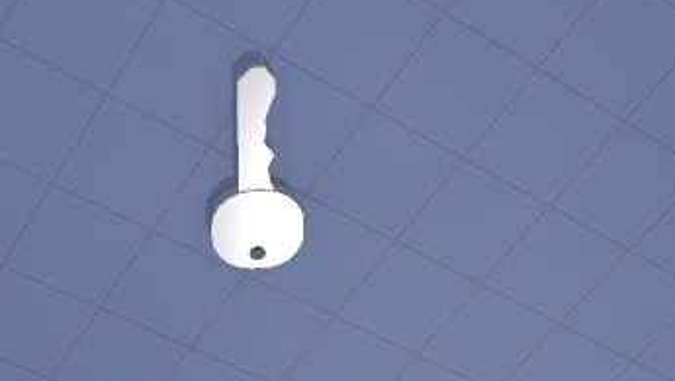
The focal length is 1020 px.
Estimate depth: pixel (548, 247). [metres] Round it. roughly 0.26 meters
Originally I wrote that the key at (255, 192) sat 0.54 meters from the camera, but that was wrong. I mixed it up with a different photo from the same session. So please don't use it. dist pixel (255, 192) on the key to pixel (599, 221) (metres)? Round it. roughly 0.09 meters
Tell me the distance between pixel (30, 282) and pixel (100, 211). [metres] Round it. roughly 0.03 meters
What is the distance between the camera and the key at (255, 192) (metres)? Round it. roughly 0.23 meters
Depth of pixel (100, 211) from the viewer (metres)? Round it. roughly 0.23 meters
